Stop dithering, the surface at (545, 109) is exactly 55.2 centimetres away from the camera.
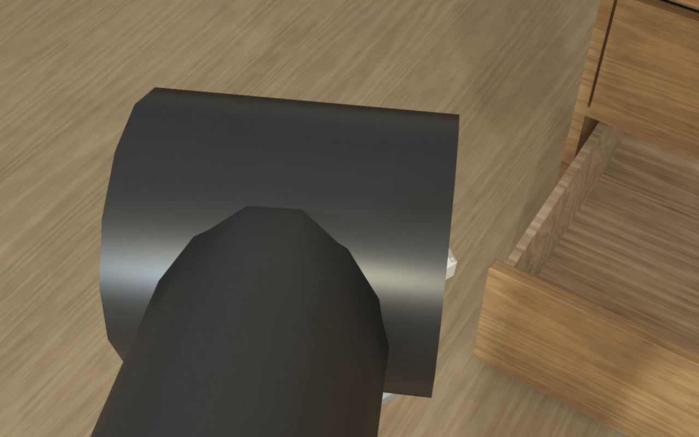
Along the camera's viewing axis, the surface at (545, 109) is 55.2 centimetres out.
